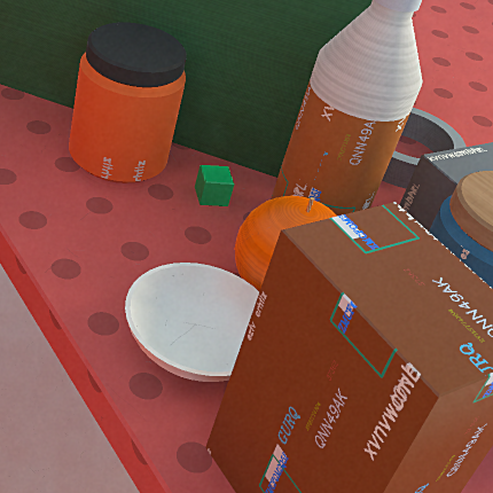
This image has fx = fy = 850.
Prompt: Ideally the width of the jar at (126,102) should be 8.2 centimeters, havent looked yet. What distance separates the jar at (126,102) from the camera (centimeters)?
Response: 58.7 centimeters

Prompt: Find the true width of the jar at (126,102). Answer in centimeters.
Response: 7.4 centimeters

